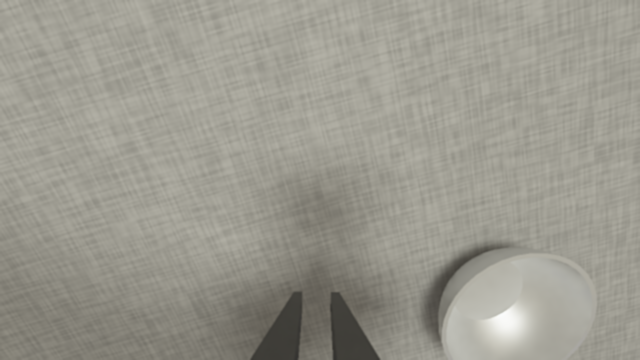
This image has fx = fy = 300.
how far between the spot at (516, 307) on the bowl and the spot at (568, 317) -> 3.1 cm.
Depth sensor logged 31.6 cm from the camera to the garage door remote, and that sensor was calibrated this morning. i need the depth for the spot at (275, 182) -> 20 cm.
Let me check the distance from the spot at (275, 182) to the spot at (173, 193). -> 6.6 cm.
